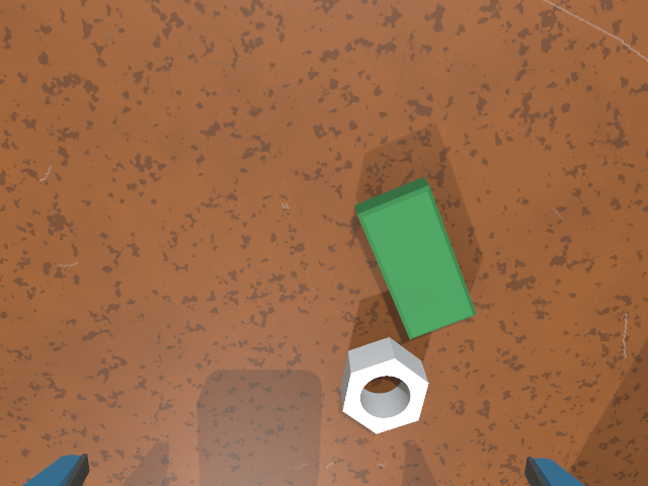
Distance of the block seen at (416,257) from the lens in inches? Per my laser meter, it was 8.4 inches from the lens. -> 8.4 inches
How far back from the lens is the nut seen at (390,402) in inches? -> About 9.6 inches
